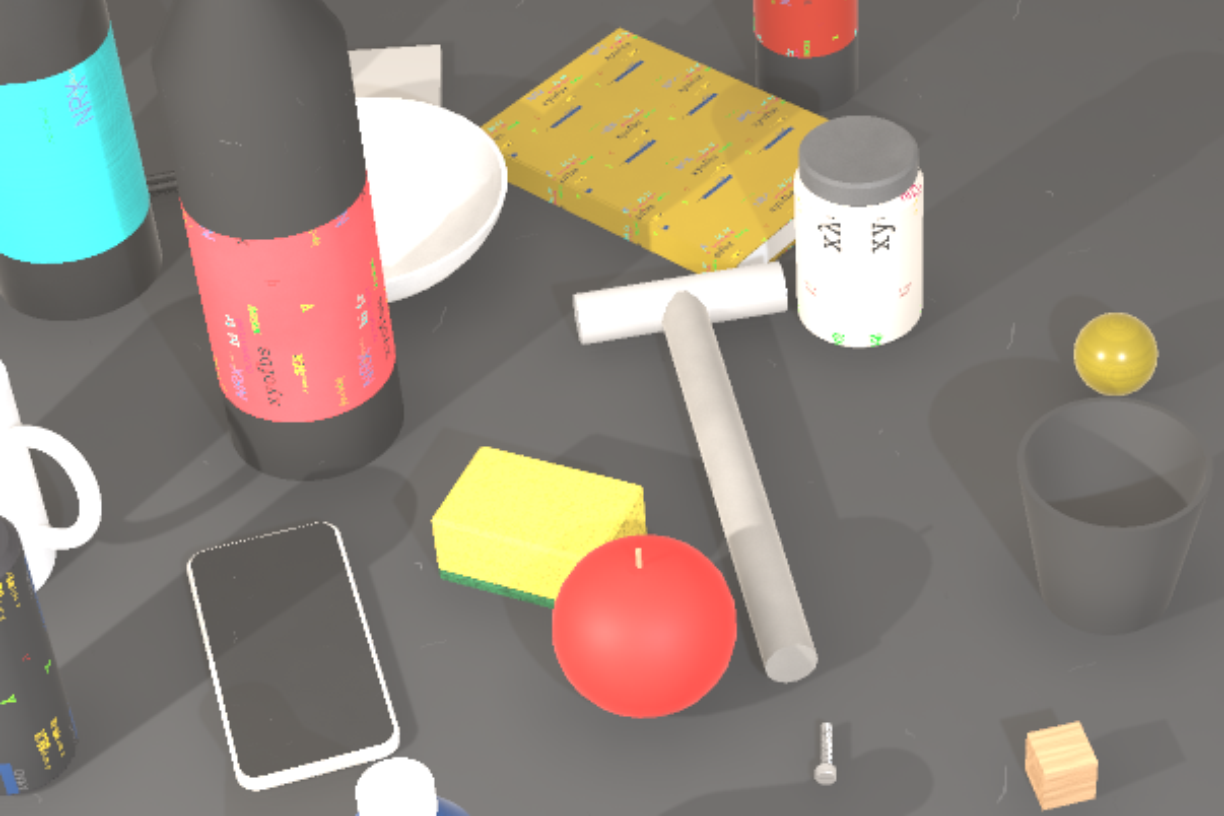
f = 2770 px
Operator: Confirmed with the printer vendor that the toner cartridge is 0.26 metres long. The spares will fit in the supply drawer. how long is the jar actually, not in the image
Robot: I'd put the jar at 0.12 metres.
